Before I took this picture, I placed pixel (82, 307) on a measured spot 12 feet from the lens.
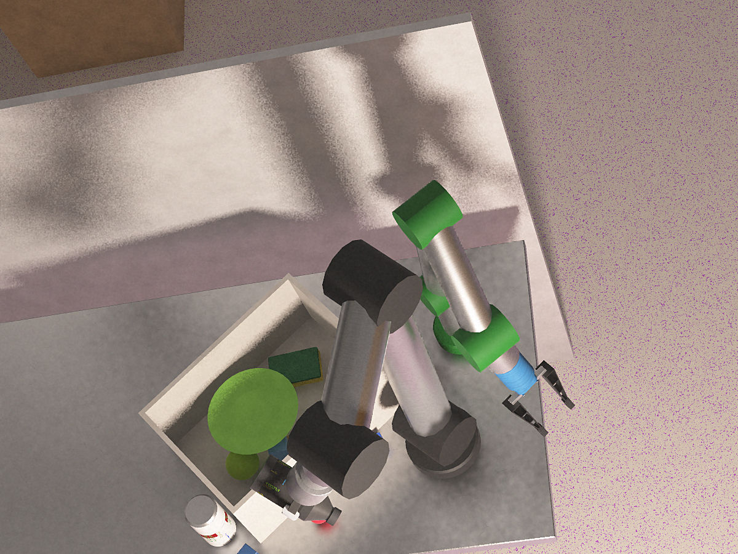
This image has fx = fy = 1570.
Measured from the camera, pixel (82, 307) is 12 feet away.
